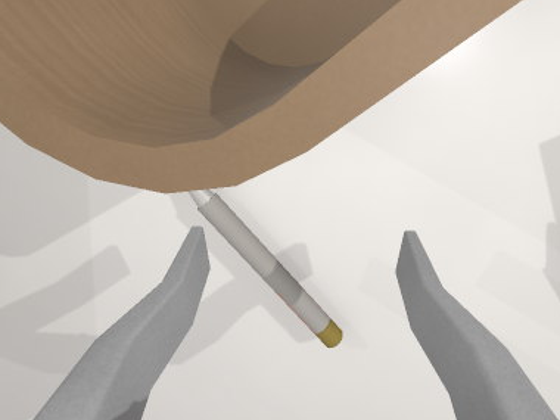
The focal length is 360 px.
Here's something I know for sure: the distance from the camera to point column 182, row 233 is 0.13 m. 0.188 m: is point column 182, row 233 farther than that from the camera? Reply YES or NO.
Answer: NO
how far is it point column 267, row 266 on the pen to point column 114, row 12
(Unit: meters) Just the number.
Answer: 0.08
